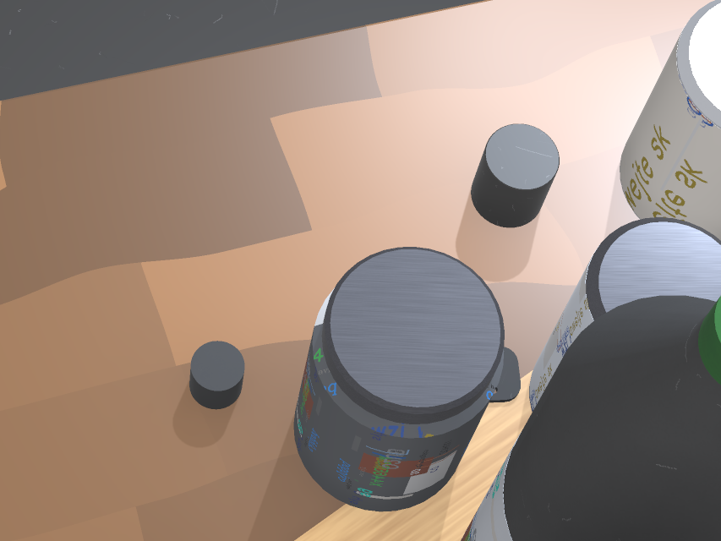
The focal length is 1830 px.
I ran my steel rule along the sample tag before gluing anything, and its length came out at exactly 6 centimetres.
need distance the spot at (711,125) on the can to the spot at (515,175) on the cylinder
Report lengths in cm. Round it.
10 centimetres
